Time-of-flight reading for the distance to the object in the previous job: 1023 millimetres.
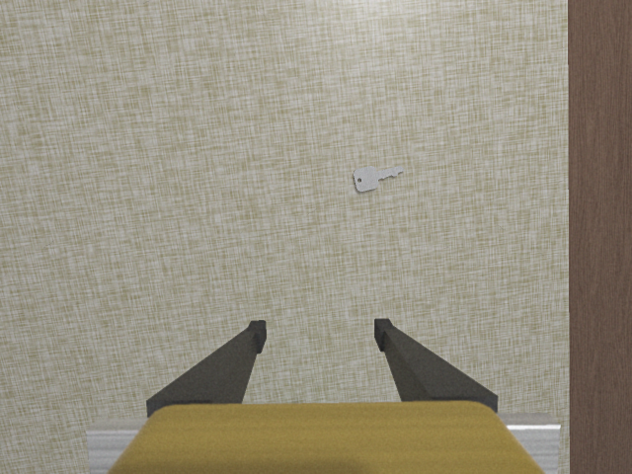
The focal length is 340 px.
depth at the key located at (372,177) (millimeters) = 308
